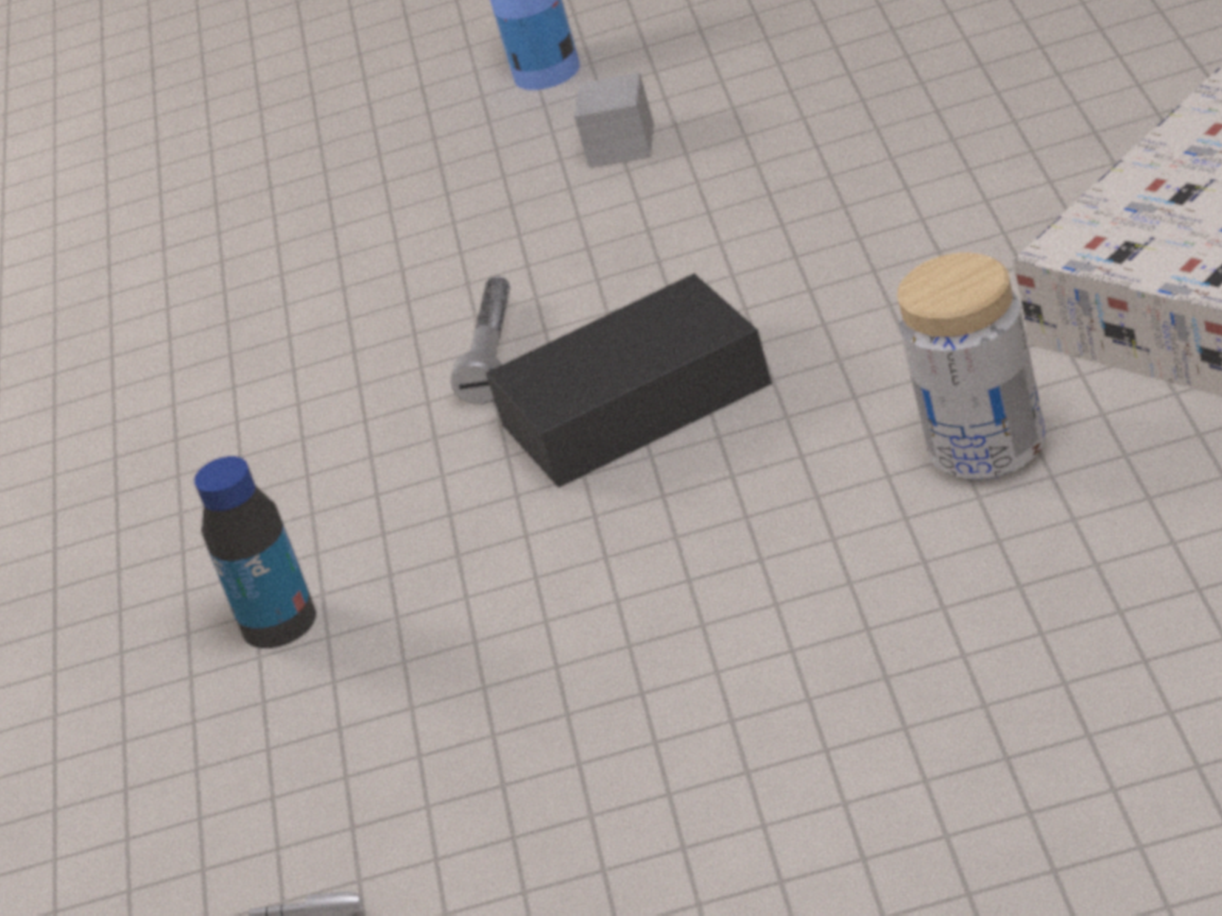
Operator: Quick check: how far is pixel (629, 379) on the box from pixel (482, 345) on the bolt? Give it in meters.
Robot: 0.13
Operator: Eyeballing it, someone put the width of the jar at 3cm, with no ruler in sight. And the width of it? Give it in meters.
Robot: 0.06
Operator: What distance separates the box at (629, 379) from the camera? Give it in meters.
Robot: 1.64
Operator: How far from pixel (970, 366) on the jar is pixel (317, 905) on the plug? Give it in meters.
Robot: 0.42
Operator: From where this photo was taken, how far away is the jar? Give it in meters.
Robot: 1.5
